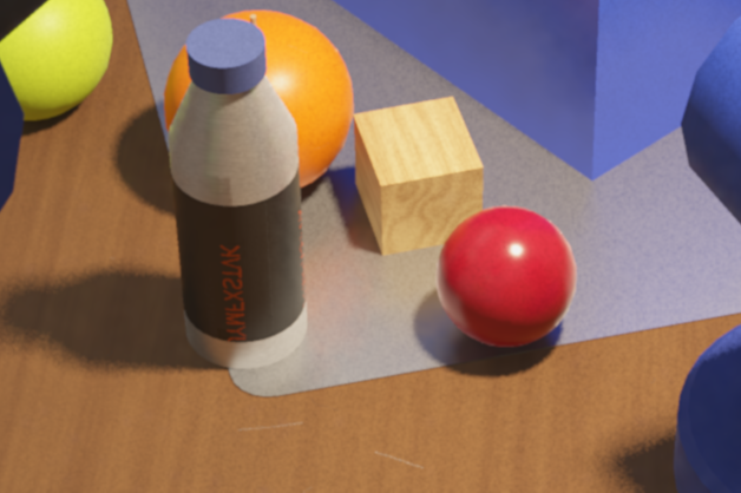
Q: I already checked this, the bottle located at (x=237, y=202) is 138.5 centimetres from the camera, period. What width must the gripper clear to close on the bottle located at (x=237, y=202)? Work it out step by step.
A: Depth = 138.5 cm (from the question)
Endpoints: (174, 198), (299, 188)
Size in pixels = √((299 - 174)² + (198 - 188)²) = 125 px
Focal length ≈ 2800 px
Real size = depth × size in pixels / focal length = 138.5 × 125 / 2800 = 6.2 cm
